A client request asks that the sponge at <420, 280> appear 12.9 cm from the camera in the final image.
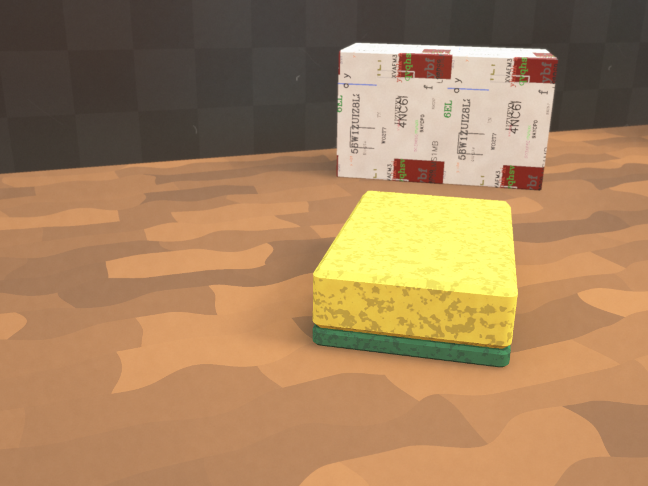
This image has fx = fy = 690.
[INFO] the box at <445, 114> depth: 39.7 cm
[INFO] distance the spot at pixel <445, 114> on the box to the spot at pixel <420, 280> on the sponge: 21.1 cm
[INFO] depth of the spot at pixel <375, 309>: 21.4 cm
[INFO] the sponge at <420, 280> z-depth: 20.9 cm
